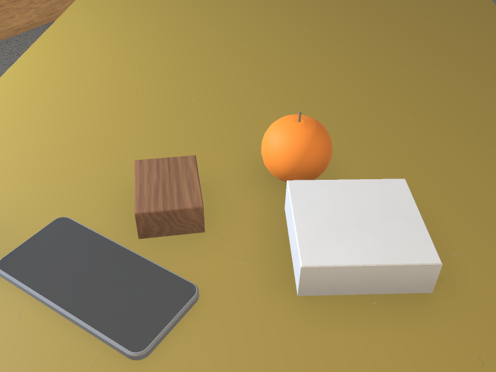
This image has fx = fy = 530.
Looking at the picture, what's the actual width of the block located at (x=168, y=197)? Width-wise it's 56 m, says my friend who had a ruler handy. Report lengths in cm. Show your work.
56 m can't be right, so I'll go by the picture.
Depth ≈ 45.2 cm
Endpoints: (134, 199), (201, 193)
Size in pixels = √((201 - 134)² + (199 - 193)²) = 67 px
Actual size = depth × size in pixels / focal length = 45.2 × 67 / 530 = 5.7 cm
